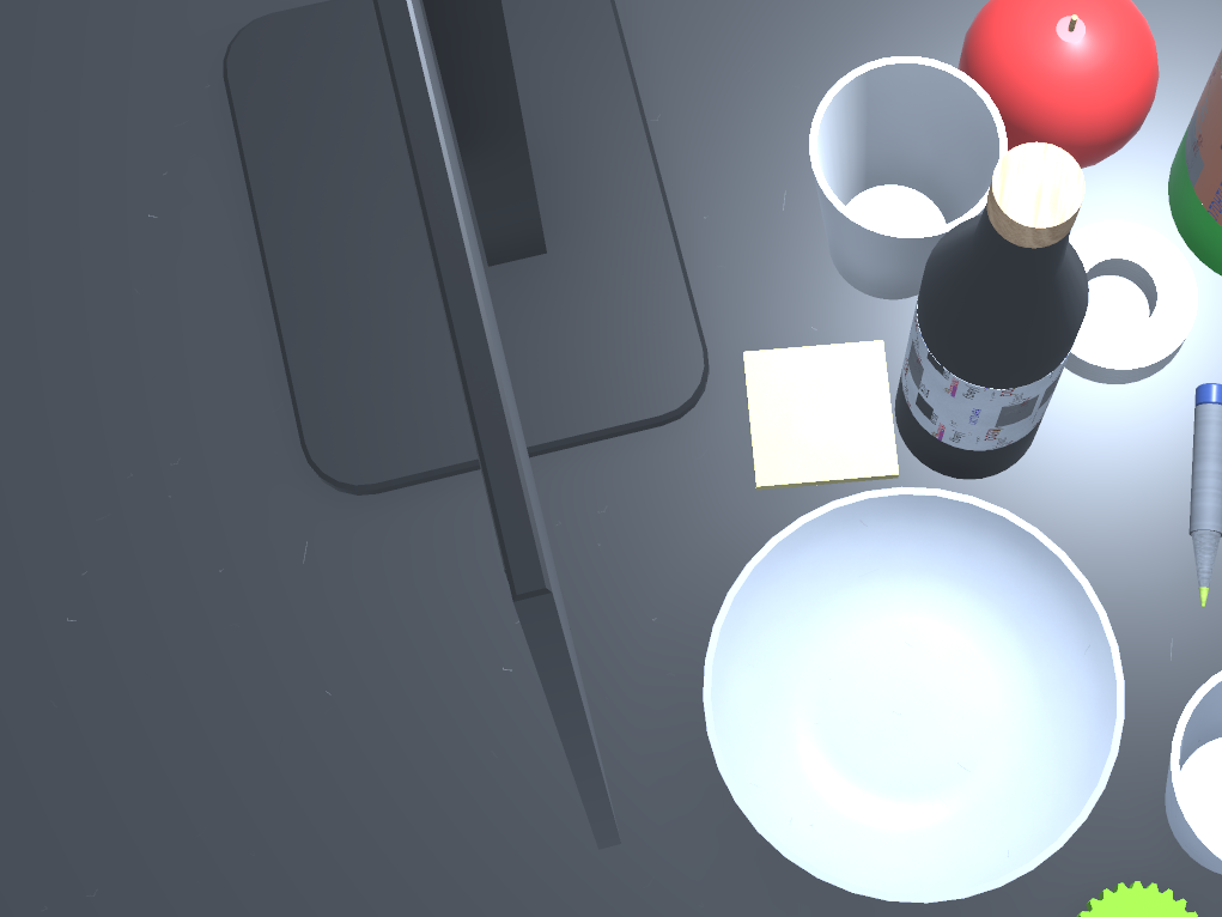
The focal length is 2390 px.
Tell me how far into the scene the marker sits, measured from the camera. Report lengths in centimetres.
96.9
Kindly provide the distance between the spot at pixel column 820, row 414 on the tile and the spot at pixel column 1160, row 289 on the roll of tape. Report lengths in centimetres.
15
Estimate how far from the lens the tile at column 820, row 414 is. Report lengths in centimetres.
98.3
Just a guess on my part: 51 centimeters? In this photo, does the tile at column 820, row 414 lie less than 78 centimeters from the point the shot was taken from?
No.
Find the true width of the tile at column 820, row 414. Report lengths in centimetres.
5.8
